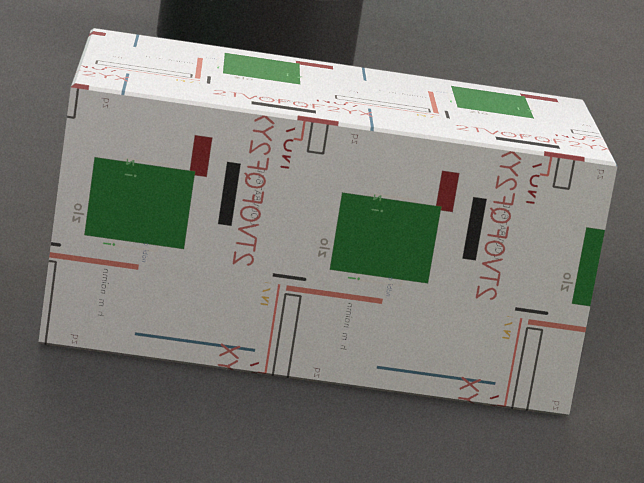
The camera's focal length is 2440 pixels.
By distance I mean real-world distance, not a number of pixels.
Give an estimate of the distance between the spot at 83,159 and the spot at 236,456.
83 millimetres.
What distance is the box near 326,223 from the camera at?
569 millimetres.
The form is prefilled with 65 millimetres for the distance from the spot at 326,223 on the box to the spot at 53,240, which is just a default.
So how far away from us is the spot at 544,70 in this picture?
967 millimetres.
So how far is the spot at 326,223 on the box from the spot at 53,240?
64 millimetres.
